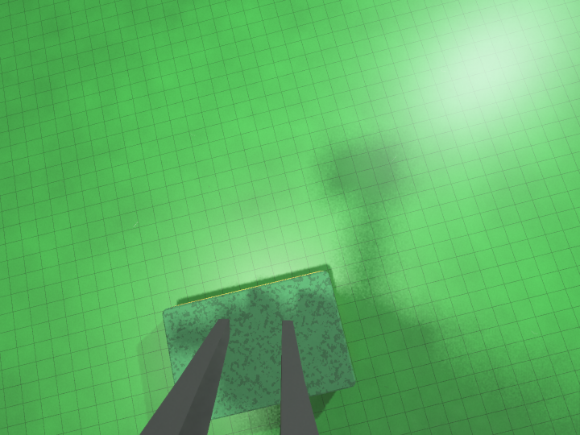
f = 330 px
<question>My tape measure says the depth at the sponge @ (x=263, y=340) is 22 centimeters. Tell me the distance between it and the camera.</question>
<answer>The sponge @ (x=263, y=340) sits 22 centimeters from the camera.</answer>
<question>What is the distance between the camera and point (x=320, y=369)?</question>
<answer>Relative to the camera, point (x=320, y=369) sits at a depth of 21.6 centimeters.</answer>
